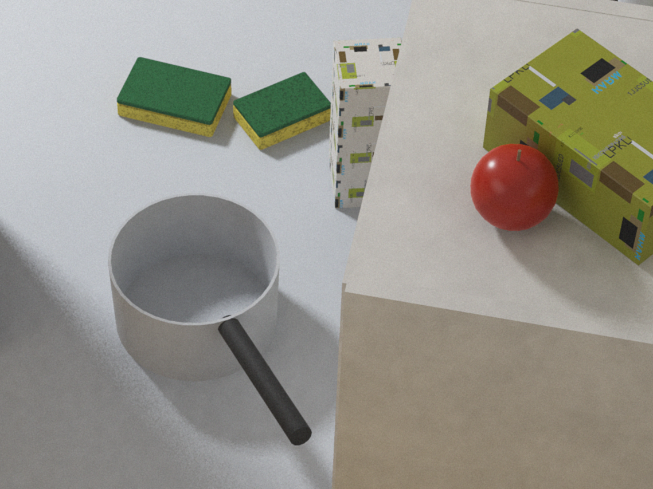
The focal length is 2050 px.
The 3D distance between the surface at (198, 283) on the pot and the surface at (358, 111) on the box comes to 0.8 feet.
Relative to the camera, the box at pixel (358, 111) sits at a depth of 6.8 feet.
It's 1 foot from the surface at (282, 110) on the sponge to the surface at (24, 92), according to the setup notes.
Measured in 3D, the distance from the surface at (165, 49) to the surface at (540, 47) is 2.7 feet.
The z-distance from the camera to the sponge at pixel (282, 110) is 7.7 feet.
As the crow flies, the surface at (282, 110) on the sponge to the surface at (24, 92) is 1 foot.
